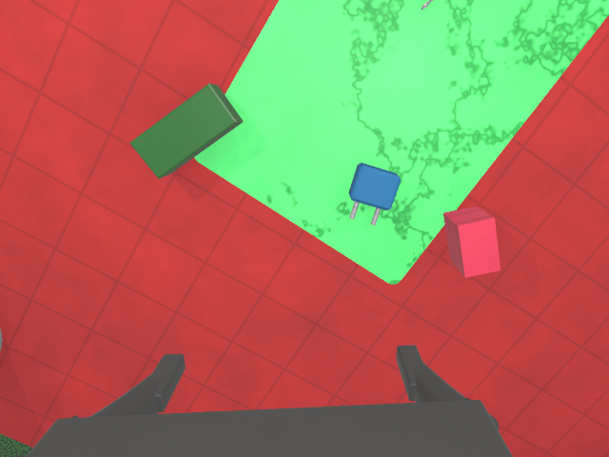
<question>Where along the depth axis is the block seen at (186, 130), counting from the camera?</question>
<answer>30.5 centimeters</answer>
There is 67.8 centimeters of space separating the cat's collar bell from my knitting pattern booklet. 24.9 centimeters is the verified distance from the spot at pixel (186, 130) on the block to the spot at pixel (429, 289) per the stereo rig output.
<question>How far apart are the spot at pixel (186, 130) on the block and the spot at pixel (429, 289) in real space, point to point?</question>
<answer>24.9 centimeters</answer>
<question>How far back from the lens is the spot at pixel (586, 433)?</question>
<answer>39.3 centimeters</answer>
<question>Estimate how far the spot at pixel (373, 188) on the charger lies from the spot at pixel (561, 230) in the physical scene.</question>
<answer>18.1 centimeters</answer>
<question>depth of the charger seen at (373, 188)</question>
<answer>30.9 centimeters</answer>
